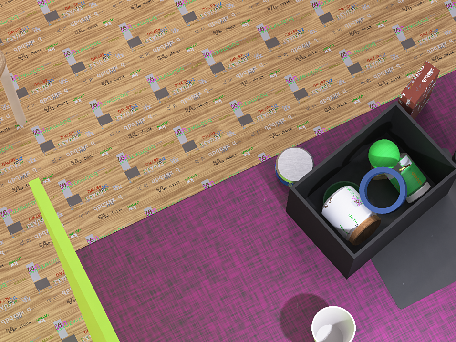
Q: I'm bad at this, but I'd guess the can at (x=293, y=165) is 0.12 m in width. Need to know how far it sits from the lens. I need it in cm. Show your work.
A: Actual span ≈ 8.6 cm
Endpoints: (277, 176), (307, 151)
Span in the image = sqrt((307 - 277)^2 + (176 - 151)^2) = 39 px
Focal length ≈ 1410 px
Depth = focal length * actual span / span in the image = 1410 * 8.6 / 39 = 310.9 cm
